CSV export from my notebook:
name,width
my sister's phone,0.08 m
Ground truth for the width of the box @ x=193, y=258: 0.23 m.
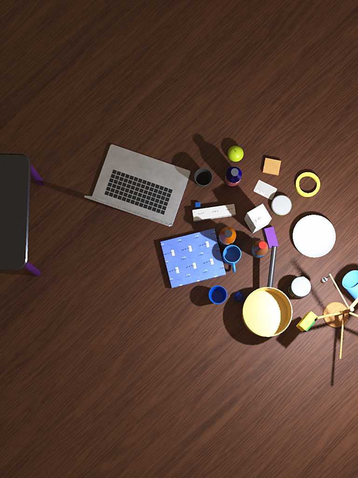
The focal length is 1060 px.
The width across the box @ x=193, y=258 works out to 0.23 m.
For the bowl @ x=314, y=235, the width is 0.18 m.
